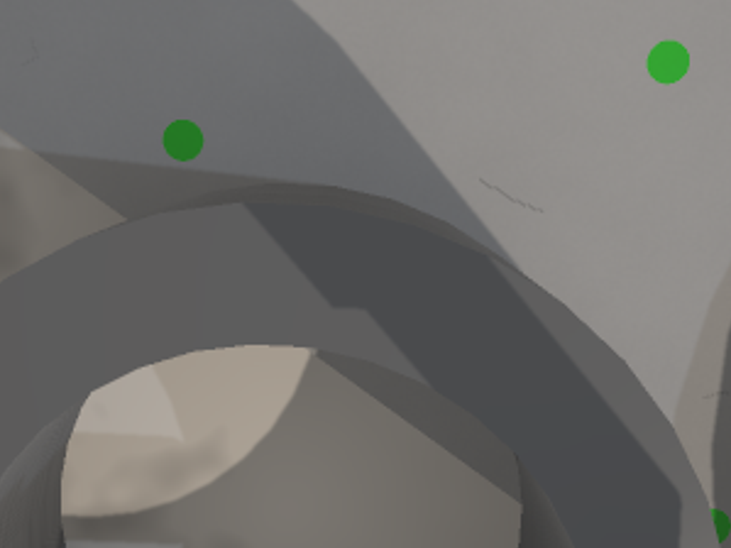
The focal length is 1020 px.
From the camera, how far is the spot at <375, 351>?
about 11.3 cm
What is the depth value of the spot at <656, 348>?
about 16.3 cm
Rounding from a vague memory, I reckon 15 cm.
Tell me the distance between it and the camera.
about 16.3 cm
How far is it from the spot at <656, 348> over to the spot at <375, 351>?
about 6.7 cm
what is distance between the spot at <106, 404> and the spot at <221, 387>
about 1.9 cm
